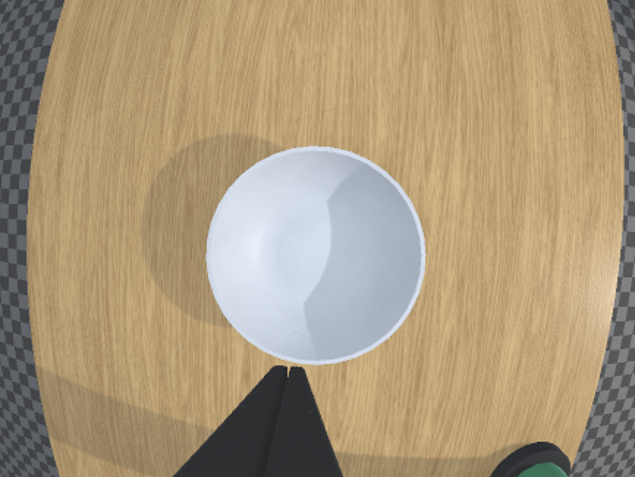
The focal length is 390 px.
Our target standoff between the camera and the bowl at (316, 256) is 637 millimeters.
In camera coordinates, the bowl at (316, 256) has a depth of 287 millimeters.
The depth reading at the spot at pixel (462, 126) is 281 millimeters.
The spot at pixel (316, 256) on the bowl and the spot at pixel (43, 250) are 257 millimeters apart.
